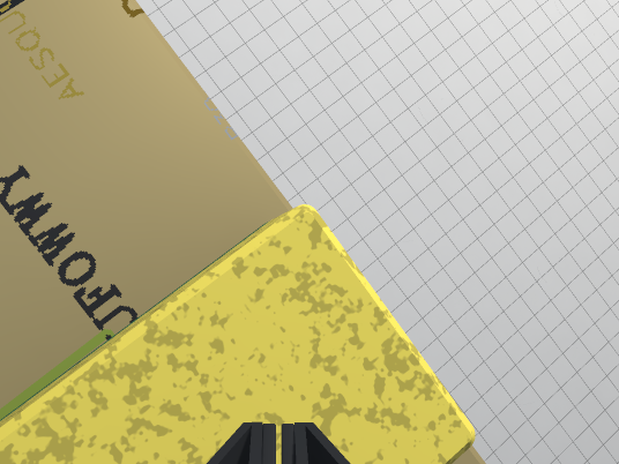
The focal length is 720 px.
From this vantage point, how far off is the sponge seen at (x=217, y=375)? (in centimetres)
14.4 centimeters
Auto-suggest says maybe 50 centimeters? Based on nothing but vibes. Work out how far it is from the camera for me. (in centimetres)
14.4 centimeters
